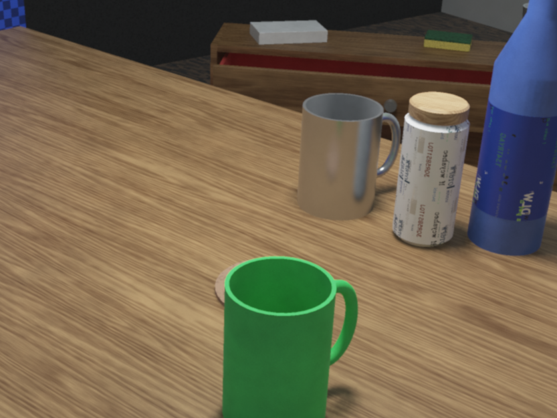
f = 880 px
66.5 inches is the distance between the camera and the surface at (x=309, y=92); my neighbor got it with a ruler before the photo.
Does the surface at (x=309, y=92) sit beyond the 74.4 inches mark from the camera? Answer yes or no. No.
